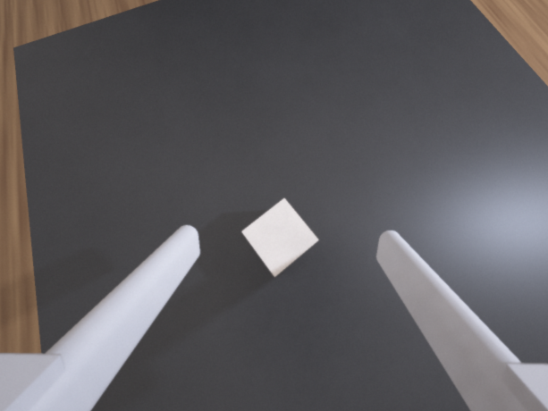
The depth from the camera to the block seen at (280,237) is 12.2 cm.
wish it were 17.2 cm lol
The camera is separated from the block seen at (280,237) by 12.2 cm.
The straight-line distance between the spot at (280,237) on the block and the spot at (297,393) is 9 cm.
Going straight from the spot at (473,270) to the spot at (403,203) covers 5.7 cm.
